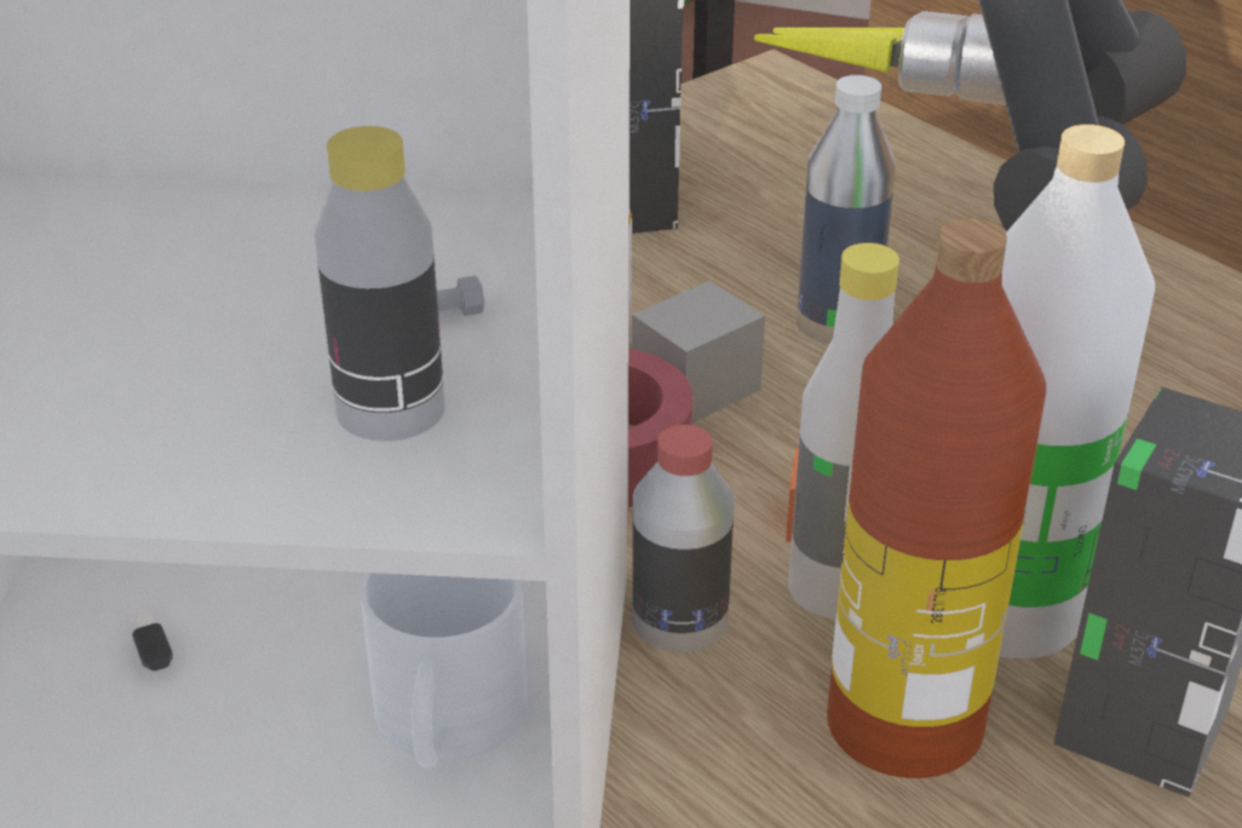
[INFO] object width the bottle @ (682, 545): 5.5 cm
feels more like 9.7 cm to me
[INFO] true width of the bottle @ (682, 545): 5.5 cm
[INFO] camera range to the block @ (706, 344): 119 cm
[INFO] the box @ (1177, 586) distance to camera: 88.8 cm
